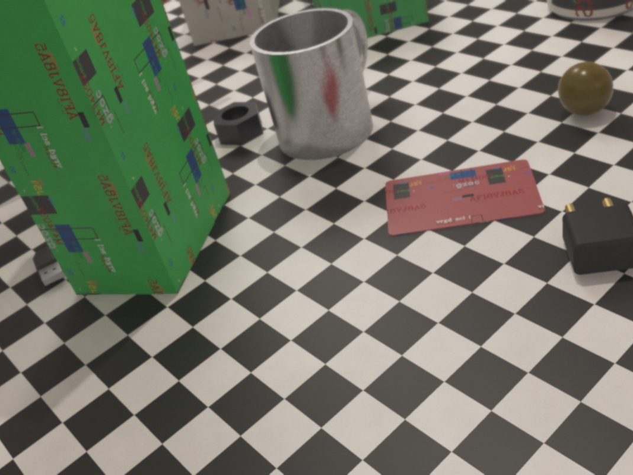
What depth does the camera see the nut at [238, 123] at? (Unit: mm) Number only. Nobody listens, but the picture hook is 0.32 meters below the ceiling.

515

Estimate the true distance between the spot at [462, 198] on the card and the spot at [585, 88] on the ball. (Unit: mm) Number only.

105

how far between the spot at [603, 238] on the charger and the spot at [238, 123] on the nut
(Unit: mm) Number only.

270

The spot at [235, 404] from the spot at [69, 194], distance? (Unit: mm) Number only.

138

